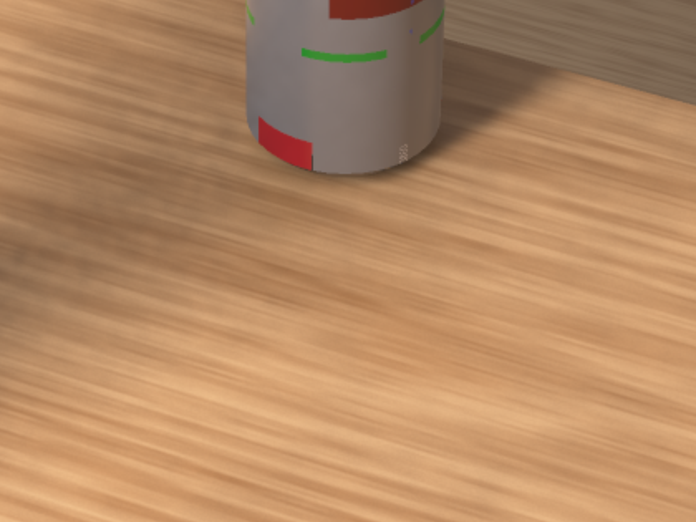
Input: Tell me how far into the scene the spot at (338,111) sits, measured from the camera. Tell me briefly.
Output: 127 cm.
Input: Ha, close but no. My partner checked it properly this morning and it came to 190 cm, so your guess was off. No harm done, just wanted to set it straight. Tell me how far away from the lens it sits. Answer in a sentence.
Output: No need to estimate: it's 190 cm.
